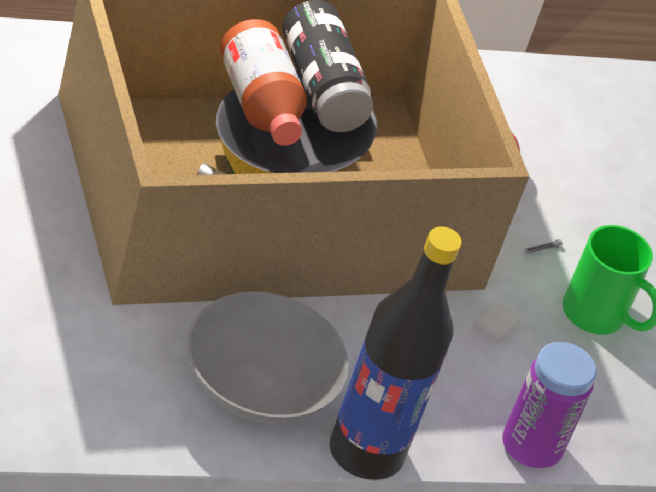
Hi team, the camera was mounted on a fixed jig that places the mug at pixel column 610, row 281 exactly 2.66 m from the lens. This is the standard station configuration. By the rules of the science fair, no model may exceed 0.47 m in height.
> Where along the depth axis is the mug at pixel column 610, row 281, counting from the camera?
2.66 m
